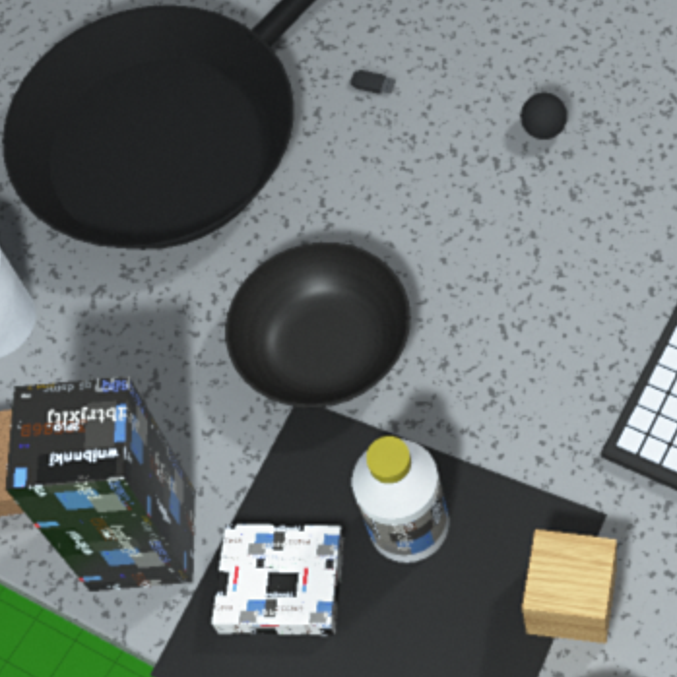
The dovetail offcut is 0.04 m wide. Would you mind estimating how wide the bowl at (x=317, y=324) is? ~0.14 m
